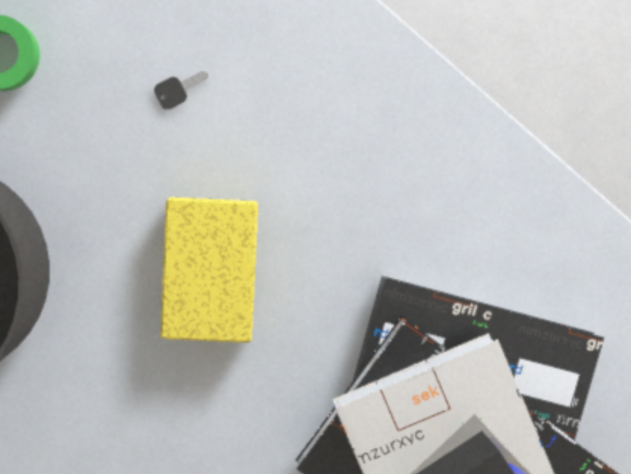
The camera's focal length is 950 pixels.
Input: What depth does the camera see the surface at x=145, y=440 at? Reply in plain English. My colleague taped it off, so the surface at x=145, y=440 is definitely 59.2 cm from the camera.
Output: 59.2 cm from the camera.
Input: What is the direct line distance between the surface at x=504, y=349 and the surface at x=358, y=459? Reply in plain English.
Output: It comes to 11.5 cm.
